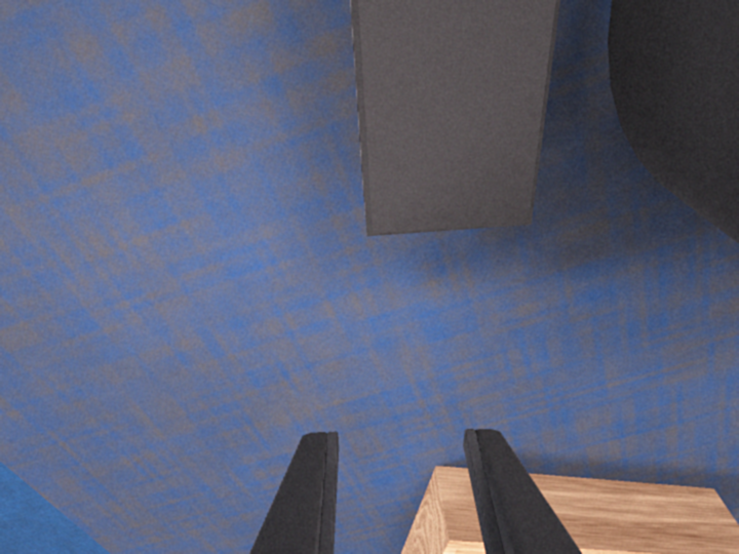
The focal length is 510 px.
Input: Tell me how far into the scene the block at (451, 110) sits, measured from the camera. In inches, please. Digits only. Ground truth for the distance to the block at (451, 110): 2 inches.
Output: 2
